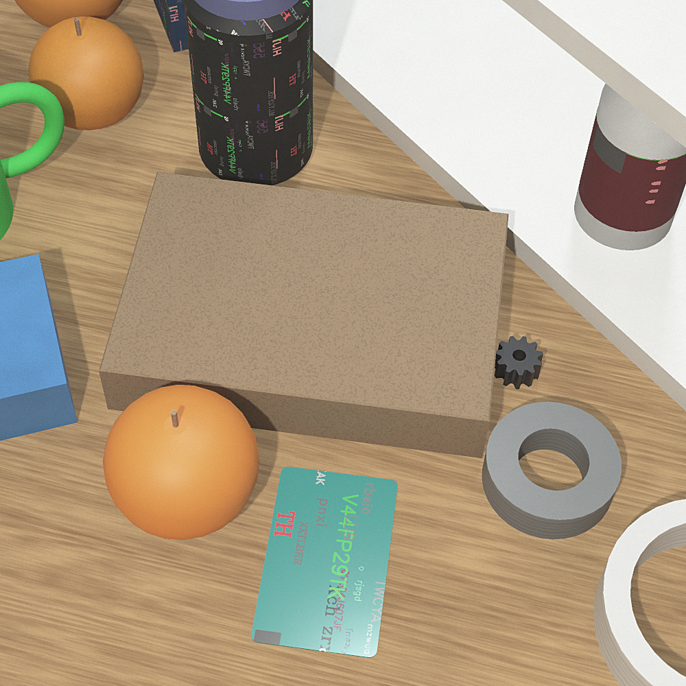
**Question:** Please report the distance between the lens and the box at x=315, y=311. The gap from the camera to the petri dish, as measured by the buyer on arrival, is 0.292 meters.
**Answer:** 0.629 meters.

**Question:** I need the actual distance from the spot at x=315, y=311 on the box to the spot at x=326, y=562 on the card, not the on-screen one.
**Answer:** 0.117 meters.

